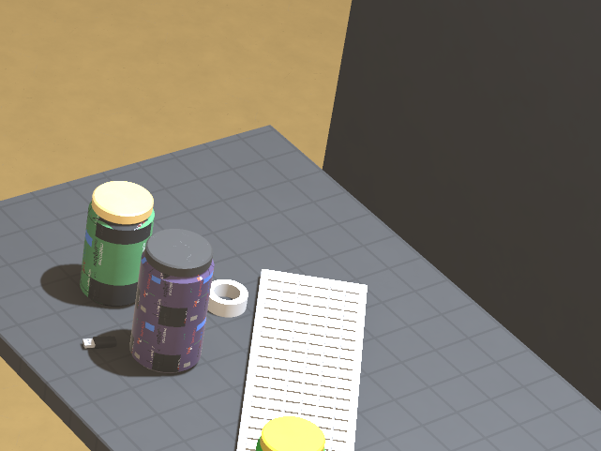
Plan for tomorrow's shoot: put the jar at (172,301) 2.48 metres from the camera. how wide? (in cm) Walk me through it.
Depth ≈ 301.3 cm
Opposite edges: (136, 295), (207, 306)
Size in pixels = √((207 − 136)² + (306 − 295)²) = 72 px
Focal length ≈ 2660 px
Physical size = depth × size in pixels / focal length = 301.3 × 72 / 2660 = 8.2 cm
